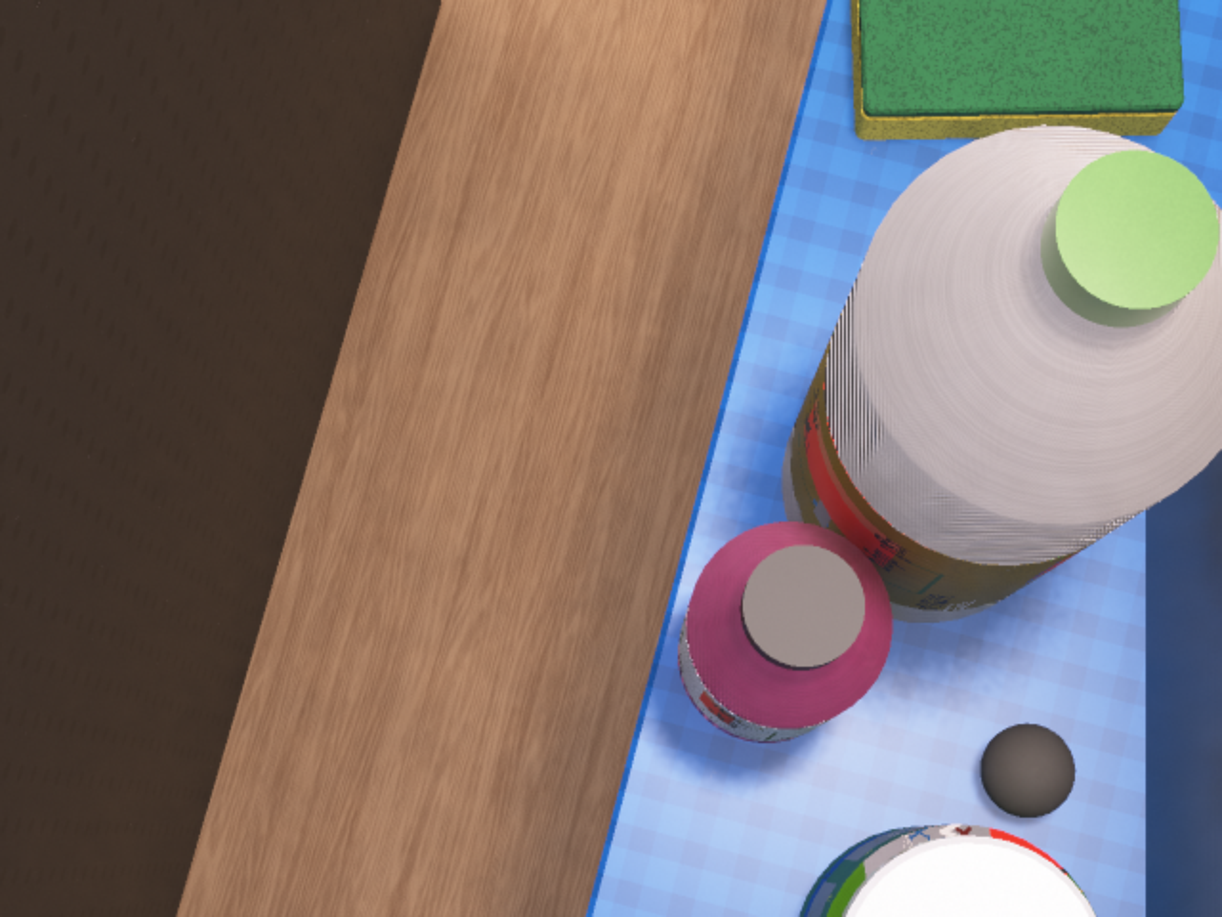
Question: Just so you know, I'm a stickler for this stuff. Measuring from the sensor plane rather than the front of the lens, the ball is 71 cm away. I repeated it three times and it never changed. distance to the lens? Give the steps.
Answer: Depth = 71.0 cm (as stated)
No estimate is needed, so the answer is 71.0 cm.
